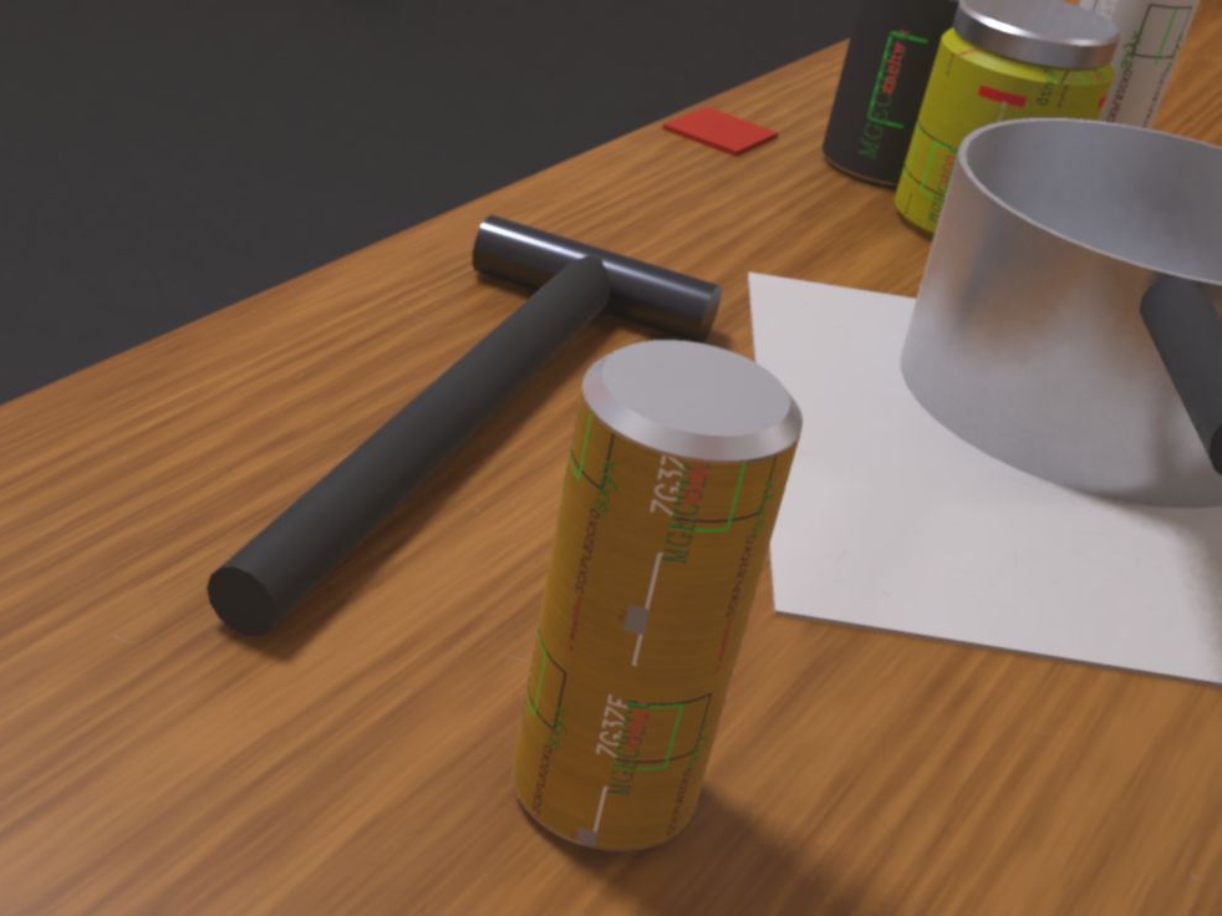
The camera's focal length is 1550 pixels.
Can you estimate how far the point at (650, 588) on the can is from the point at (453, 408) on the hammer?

Around 211 millimetres.

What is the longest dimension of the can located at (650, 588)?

Looks like 138 millimetres.

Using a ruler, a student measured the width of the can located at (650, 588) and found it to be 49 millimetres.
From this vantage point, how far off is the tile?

The camera is 869 millimetres from the tile.

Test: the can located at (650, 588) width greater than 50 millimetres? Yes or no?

No.

